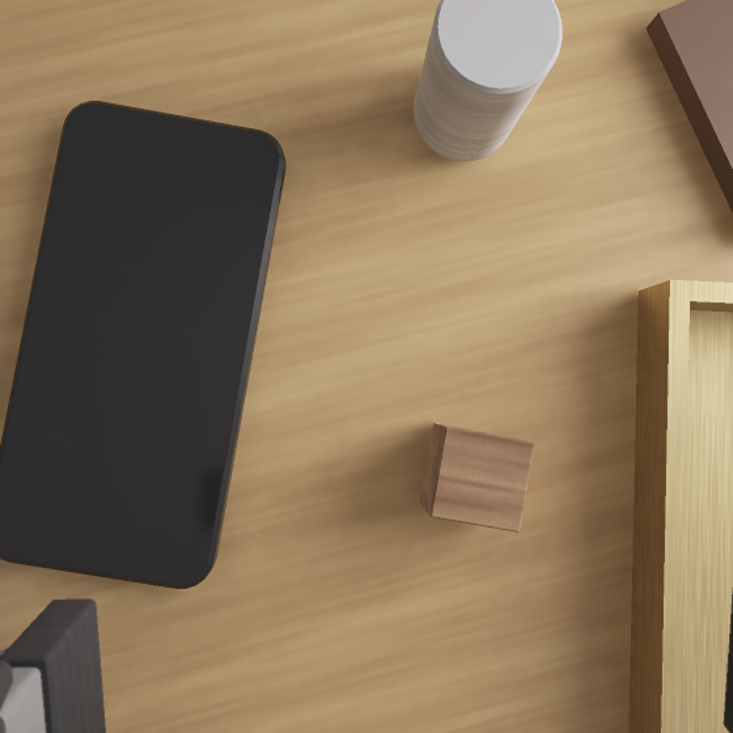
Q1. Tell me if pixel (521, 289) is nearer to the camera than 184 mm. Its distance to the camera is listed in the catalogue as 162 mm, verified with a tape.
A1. yes

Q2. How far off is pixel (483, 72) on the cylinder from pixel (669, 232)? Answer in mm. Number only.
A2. 71

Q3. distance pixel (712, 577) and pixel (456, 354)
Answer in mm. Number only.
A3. 84

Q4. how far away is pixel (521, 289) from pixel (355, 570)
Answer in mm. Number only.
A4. 81

